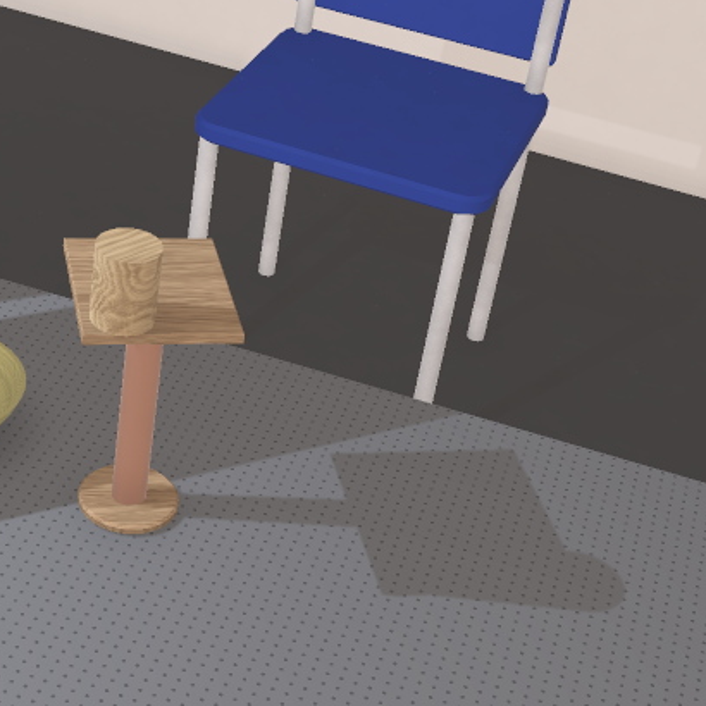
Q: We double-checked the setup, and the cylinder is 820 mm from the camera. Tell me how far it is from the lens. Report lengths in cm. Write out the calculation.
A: Depth = 82.0 cm (your figure)
No estimate is needed, so the answer is 82.0 cm.
